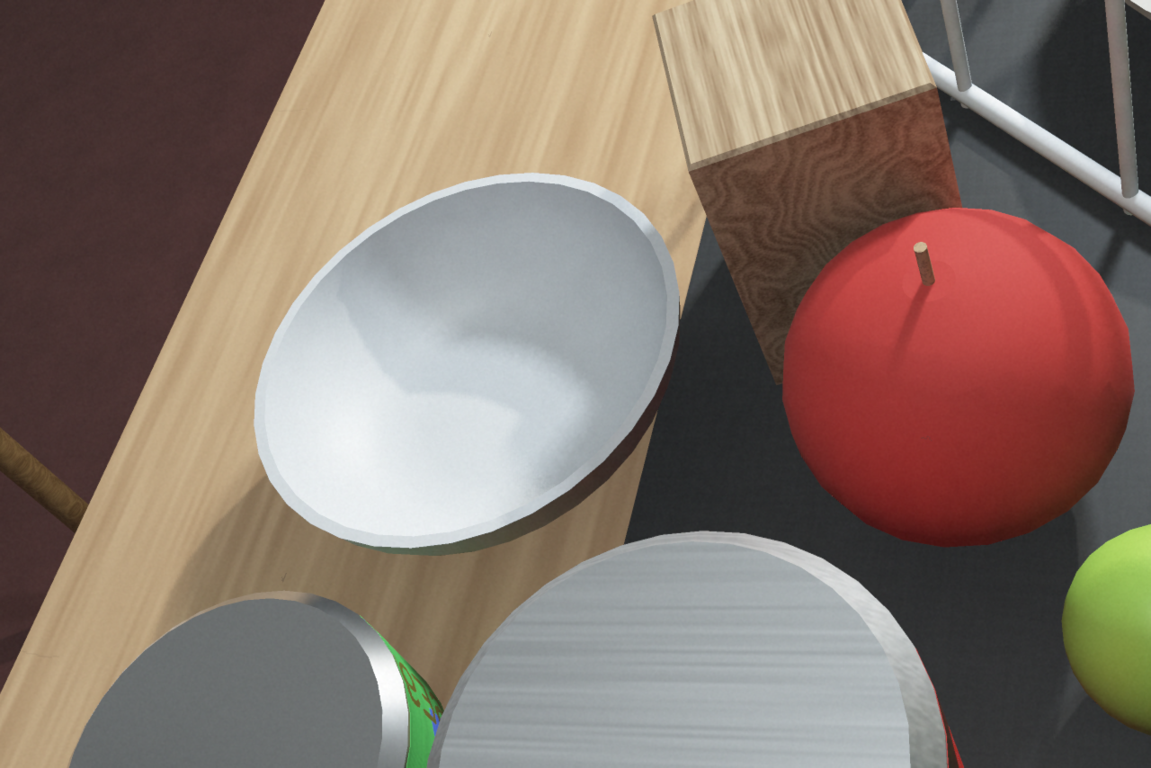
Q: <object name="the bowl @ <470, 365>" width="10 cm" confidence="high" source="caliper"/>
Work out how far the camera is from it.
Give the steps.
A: Physical span = 10.0 cm (as stated)
Endpoints: (293, 508), (652, 225)
Span in pixels = √((652 - 293)² + (508 - 225)²) = 457 px
Focal length ≈ 1490 px
Depth = focal length · physical span / span in pixels = 1490 · 10.0 / 457 = 32.6 cm
